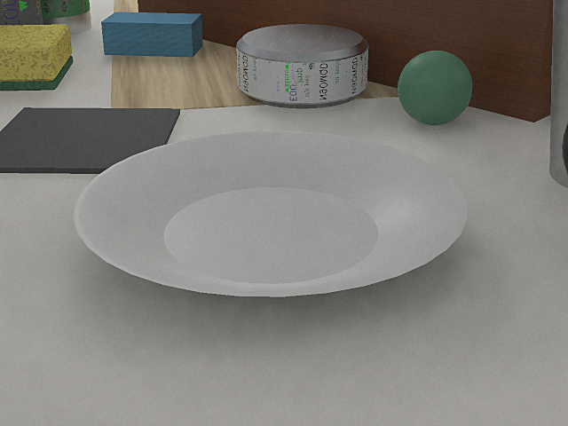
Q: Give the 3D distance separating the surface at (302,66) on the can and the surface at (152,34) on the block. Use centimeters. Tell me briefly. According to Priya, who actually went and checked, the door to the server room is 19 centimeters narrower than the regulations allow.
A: I get 17 cm.
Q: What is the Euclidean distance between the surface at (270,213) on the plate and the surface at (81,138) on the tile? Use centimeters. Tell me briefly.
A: About 14.7 cm apart.
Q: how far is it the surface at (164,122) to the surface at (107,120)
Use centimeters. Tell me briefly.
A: Roughly 3.5 cm in a straight line.
